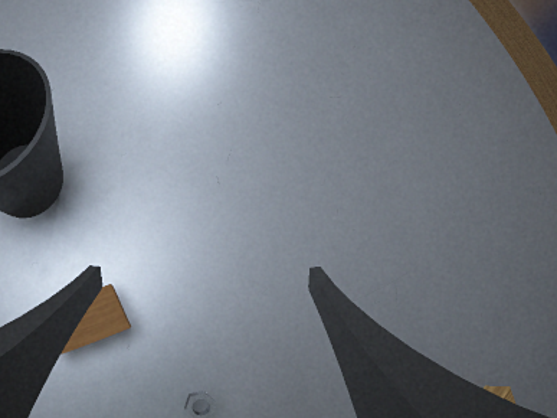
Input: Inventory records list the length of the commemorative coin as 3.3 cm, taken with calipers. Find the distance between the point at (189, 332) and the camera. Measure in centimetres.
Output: 24.1
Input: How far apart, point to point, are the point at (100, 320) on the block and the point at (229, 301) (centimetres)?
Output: 9.5
